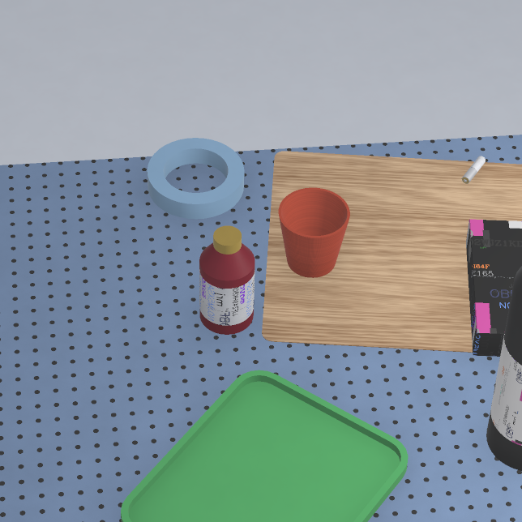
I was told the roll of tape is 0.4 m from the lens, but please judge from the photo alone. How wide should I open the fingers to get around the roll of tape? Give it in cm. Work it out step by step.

Distance ≈ 213.1 cm
Edge pixels: (147, 178), (243, 178)
Size in the image = 243 - 147 = 96 px
Focal length ≈ 1830 px
Real size = distance * size in the image / focal length = 213.1 * 96 / 1830 = 11.2 cm
